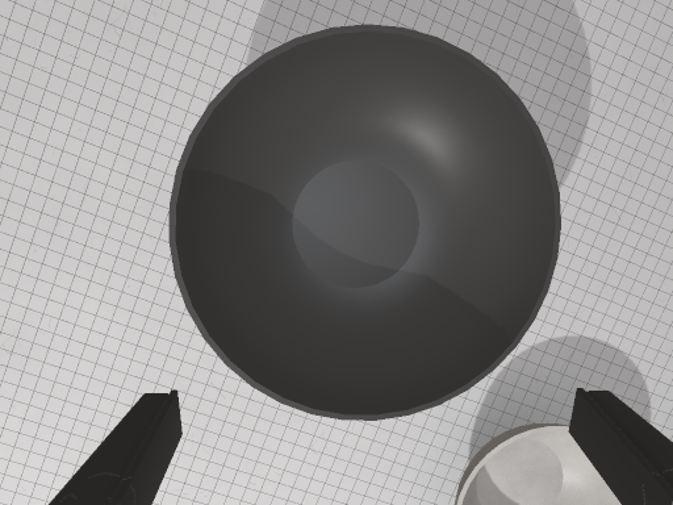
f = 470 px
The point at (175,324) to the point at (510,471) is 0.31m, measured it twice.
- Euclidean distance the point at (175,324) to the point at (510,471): 0.31m
